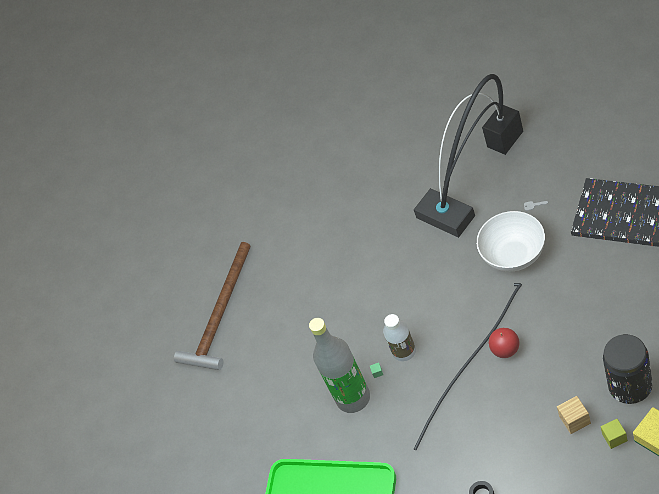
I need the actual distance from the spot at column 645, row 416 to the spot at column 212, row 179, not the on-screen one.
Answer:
around 1.23 m
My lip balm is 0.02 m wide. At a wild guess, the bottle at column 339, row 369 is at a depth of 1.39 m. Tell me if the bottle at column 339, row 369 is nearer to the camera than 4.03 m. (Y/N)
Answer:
Y
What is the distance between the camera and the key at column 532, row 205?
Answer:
around 3.14 m
